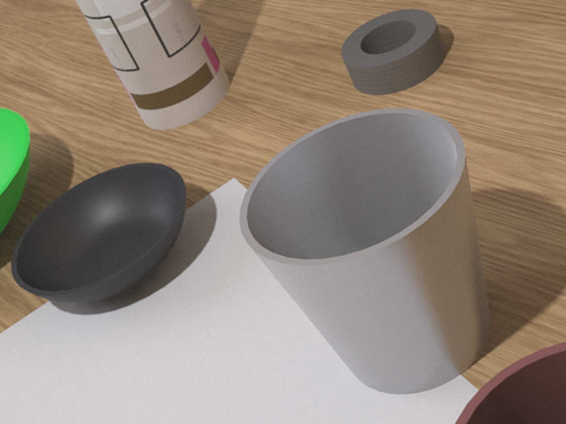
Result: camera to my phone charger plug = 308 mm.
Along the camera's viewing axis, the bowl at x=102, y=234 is 571 mm out.
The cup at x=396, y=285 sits 364 mm from the camera.
